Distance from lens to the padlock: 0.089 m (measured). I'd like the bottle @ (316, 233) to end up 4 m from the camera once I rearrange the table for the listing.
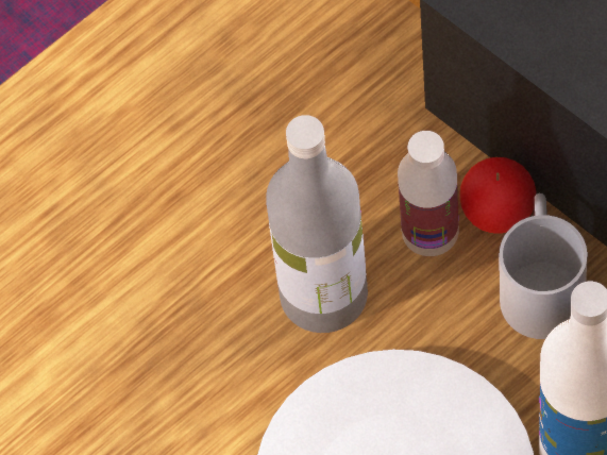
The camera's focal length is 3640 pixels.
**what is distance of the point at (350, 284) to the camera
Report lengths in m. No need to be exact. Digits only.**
3.1

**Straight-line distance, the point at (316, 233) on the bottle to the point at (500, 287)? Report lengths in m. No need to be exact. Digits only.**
0.2

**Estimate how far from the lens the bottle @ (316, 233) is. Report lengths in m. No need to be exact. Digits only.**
2.9

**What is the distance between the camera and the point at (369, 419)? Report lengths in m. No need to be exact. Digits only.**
3.1

